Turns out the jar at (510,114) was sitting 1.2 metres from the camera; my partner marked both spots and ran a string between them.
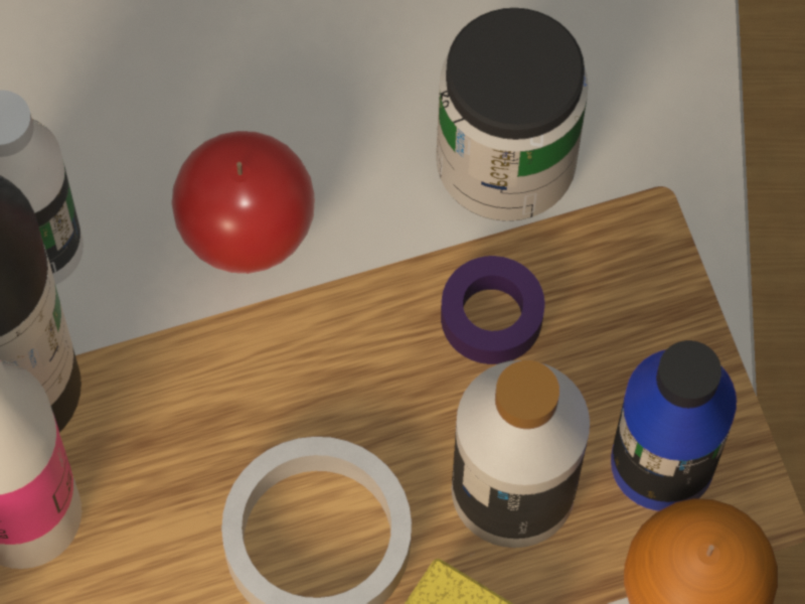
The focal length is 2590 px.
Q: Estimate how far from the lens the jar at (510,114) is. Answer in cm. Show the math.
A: Depth = 120.0 cm (your figure)
No estimate is needed, so the answer is 120.0 cm.
